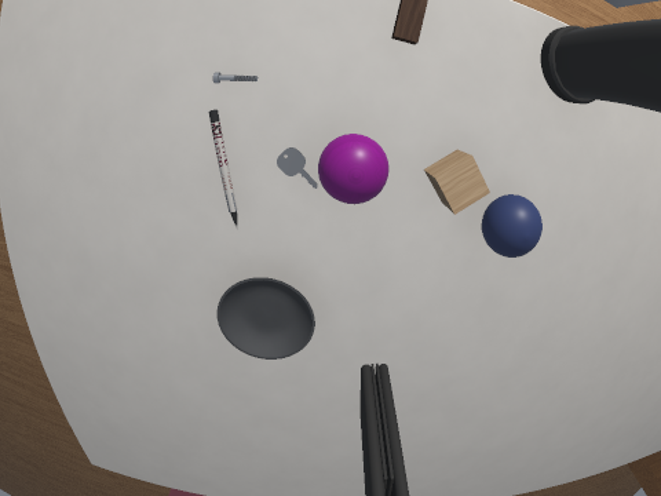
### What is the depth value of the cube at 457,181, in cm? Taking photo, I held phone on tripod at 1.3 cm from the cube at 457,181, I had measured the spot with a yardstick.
That 1.3 cm doesn't fit this picture. I'd estimate 31.4 cm.

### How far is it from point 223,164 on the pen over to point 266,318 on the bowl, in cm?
Just about 18.6 cm.

